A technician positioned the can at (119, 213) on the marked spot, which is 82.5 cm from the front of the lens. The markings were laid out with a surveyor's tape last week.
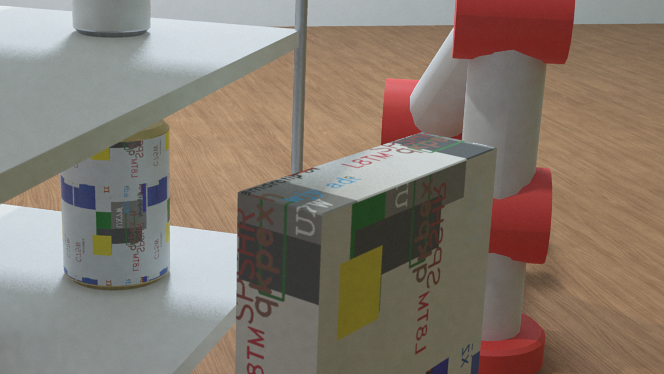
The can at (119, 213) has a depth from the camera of 82.5 cm.
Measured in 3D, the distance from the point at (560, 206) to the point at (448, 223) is 108.8 cm.
